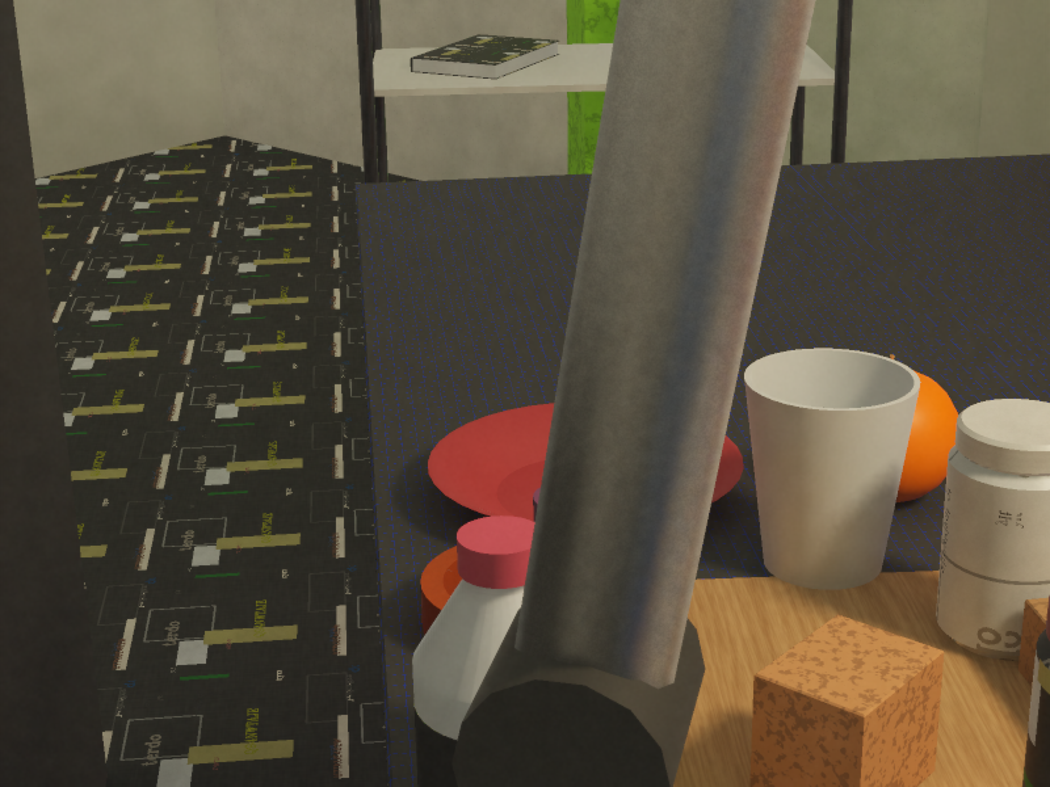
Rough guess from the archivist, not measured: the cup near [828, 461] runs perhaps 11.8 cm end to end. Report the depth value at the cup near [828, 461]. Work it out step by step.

Physical span ≈ 12.6 cm
Opposite edges: (832, 349), (832, 589)
Span in pixels = 589 - 349 = 240 px
Focal length ≈ 1770 px
Distance from the camera = focal length * physical span / span in pixels = 1770 * 12.6 / 240 = 92.9 cm
